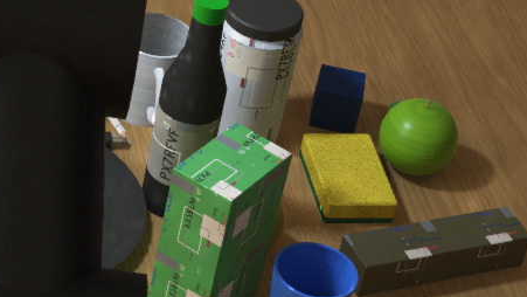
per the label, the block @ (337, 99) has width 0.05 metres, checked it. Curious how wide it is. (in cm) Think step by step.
Real size = 5.0 cm (from the question)
Answer: 5.0 cm
